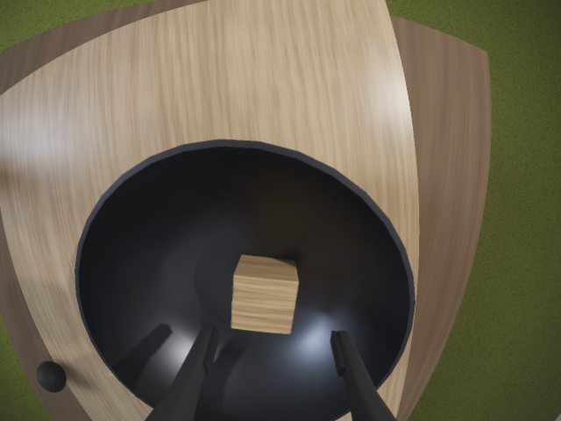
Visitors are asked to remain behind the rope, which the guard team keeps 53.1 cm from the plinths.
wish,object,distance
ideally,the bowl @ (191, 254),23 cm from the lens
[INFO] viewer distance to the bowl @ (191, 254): 17.5 cm
